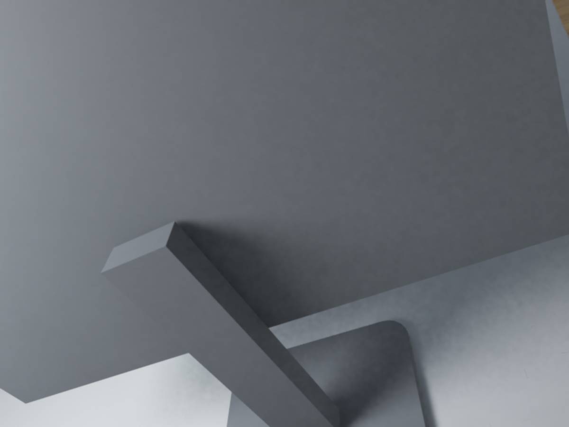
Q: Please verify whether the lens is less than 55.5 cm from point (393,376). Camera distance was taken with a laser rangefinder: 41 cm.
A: yes
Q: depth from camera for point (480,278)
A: approx. 45.1 cm
